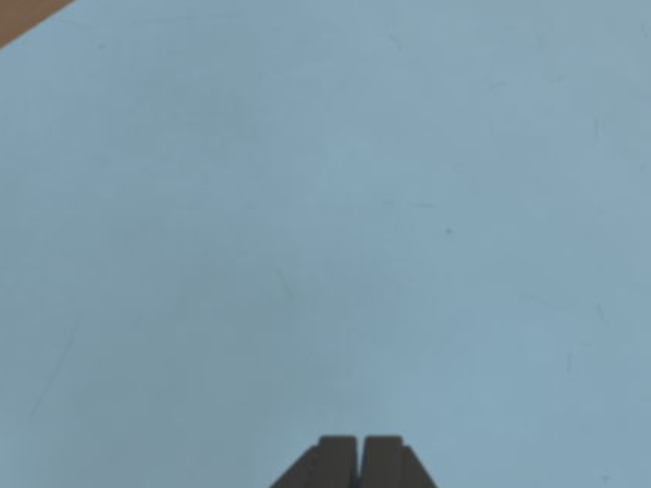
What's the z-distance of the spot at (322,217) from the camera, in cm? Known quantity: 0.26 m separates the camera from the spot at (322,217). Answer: 26 centimeters
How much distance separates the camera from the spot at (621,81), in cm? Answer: 36.2 centimeters
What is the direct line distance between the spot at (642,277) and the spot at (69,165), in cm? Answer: 20.6 centimeters
